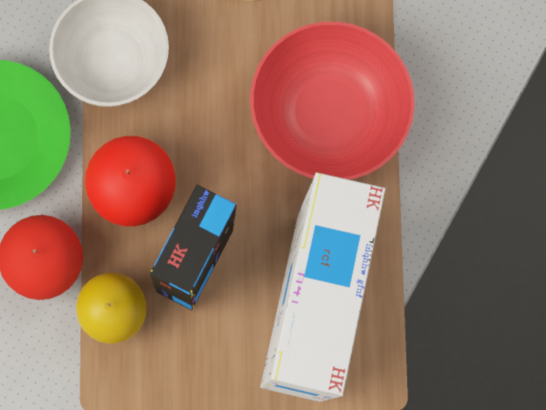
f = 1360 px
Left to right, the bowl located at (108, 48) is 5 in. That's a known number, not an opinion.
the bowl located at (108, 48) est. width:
5 in
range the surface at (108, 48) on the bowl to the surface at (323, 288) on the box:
17.3 in
